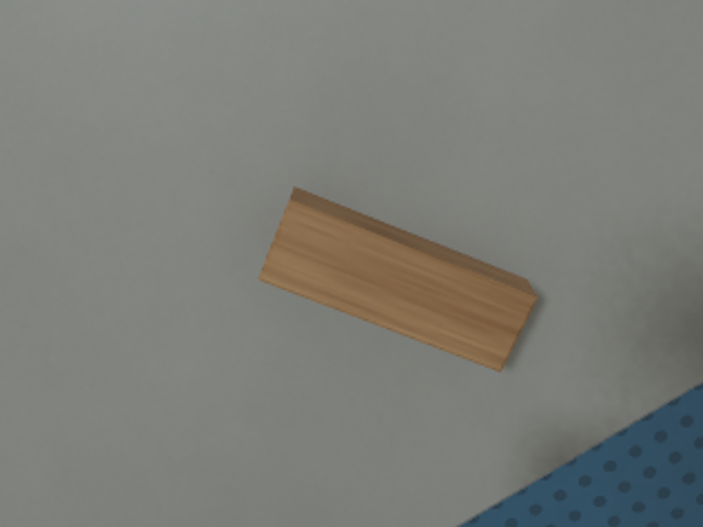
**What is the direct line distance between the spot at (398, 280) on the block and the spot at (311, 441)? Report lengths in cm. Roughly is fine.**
6 centimetres.

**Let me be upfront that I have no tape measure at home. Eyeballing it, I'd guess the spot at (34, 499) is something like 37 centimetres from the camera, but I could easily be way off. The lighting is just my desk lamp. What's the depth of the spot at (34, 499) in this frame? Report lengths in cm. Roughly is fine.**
26 centimetres.

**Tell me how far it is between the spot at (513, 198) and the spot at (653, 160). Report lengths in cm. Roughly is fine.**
4 centimetres.

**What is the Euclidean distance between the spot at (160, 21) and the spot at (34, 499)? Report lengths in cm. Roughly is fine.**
15 centimetres.

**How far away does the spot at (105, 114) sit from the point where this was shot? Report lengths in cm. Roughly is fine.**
23 centimetres.

